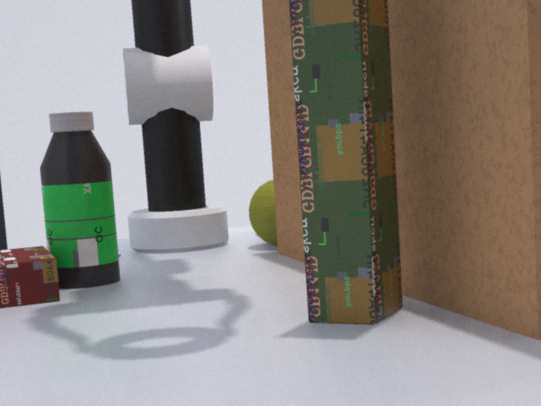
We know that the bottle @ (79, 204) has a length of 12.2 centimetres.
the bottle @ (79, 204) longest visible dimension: 12.2 centimetres
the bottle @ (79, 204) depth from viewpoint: 65.8 centimetres
